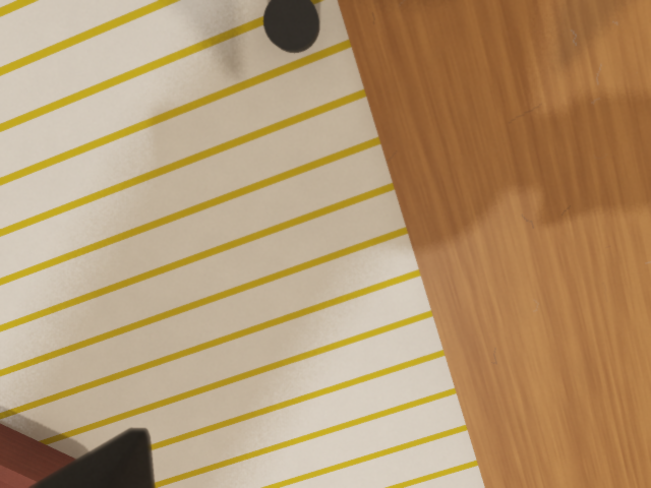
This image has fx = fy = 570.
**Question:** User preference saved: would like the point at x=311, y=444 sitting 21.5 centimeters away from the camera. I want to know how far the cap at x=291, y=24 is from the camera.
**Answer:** 18.2 centimeters

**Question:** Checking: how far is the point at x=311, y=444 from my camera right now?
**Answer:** 23.4 centimeters

